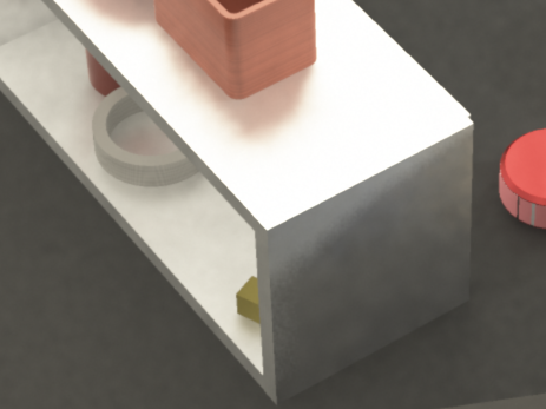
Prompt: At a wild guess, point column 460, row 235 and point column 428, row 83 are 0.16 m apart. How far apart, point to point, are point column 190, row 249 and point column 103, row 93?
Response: about 0.19 m

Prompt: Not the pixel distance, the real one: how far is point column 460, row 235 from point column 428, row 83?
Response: about 0.13 m

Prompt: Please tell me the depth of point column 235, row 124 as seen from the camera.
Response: about 2.03 m

